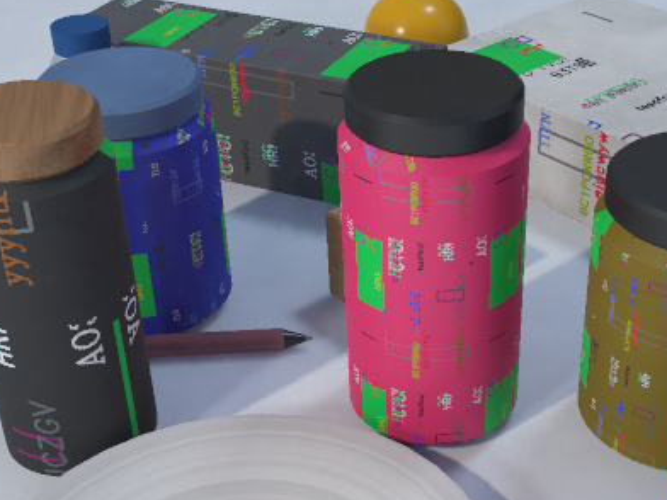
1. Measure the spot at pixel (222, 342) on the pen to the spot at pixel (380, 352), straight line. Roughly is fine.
10 centimetres.
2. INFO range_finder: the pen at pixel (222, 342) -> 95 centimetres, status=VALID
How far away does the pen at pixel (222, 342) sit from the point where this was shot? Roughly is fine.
95 centimetres.
